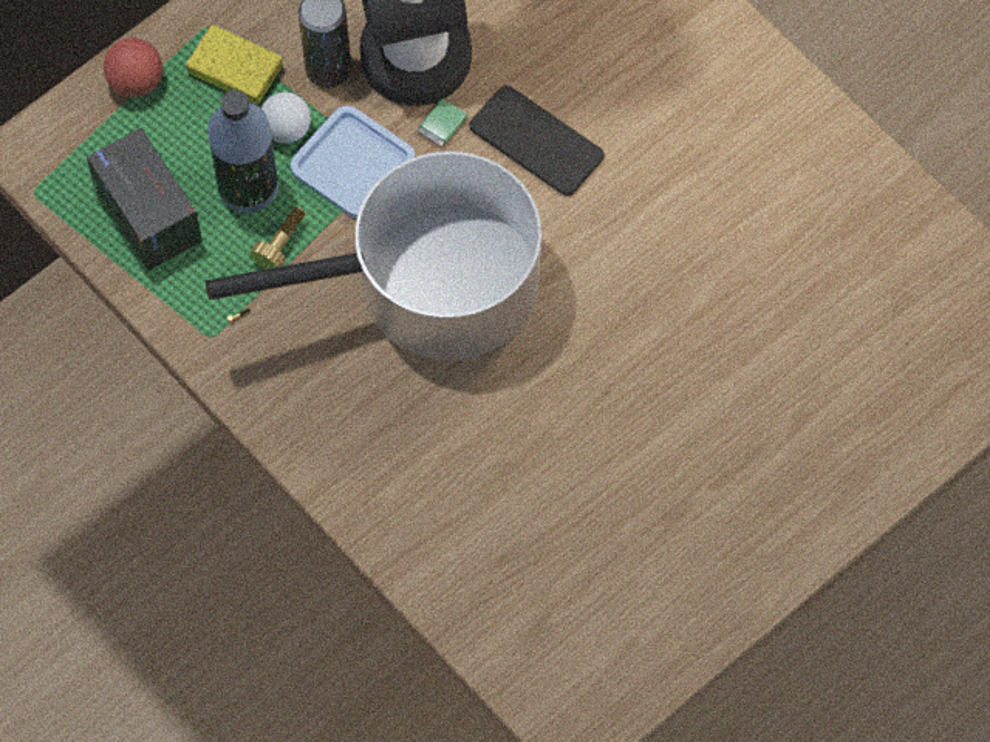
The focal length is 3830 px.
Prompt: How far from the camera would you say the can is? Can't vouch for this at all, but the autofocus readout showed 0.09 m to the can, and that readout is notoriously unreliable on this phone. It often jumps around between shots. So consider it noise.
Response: approx. 4.23 m

